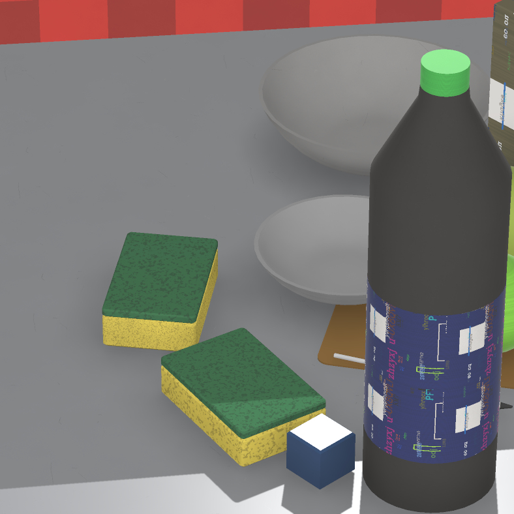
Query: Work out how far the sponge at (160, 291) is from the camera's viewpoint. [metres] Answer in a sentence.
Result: The range from the camera to the sponge at (160, 291) is 2.15 metres.
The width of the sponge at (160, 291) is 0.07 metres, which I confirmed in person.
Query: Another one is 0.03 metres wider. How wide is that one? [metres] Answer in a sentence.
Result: Going by the figure you gave, it's 0.1 metres.
